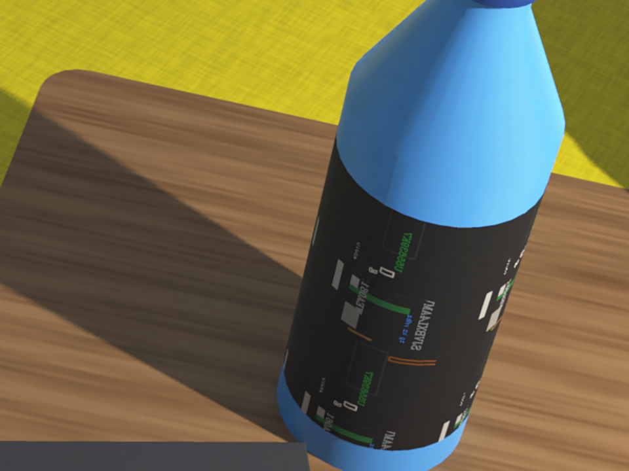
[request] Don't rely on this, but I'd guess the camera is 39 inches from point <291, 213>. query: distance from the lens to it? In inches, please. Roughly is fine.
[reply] 29 inches from the camera.
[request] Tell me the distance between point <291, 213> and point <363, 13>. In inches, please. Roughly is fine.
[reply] It comes to 6 inches.
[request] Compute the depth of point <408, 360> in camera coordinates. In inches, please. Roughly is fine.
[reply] It's roughly 24 inches from the lens.
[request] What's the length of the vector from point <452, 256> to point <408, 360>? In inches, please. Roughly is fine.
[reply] It comes to 2 inches.
